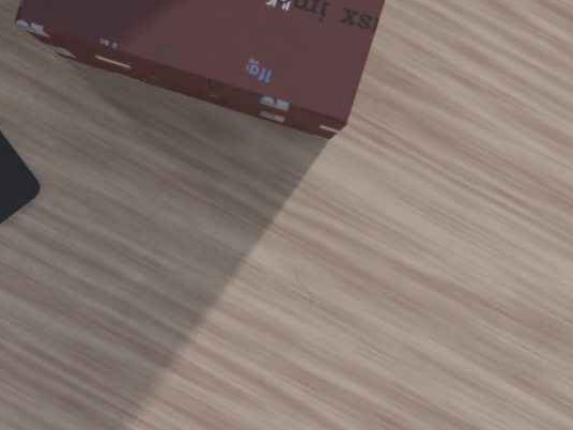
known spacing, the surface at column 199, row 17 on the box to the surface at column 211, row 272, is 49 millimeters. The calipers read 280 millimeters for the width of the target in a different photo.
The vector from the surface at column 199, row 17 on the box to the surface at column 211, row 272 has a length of 49 millimeters.
